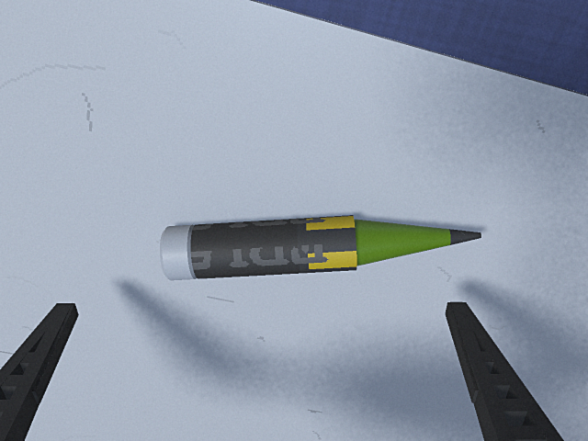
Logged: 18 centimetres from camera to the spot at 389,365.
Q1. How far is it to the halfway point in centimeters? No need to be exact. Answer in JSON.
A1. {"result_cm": 9}

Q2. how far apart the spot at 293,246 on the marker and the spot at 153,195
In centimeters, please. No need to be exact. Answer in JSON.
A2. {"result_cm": 4}

